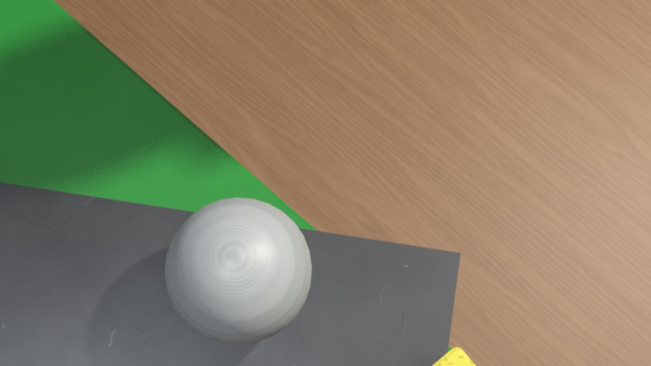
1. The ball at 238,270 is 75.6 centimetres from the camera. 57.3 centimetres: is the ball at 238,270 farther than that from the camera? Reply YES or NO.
YES
